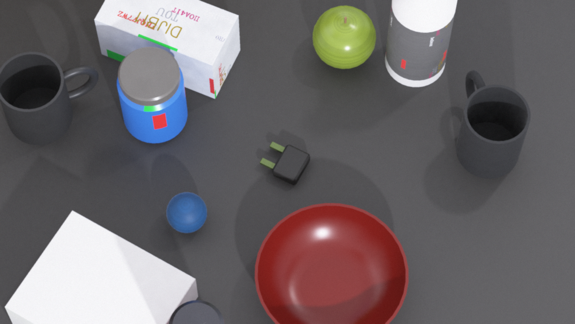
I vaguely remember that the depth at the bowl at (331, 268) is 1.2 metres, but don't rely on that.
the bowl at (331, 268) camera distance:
1.64 metres
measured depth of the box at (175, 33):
1.68 metres
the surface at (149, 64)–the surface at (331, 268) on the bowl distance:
0.28 metres
